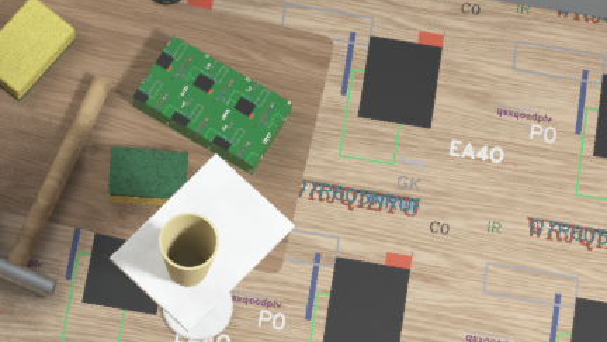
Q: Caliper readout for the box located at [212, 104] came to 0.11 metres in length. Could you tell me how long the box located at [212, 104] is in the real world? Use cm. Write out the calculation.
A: Actual size = 11.0 cm, as given
So the length is 11.0 cm.
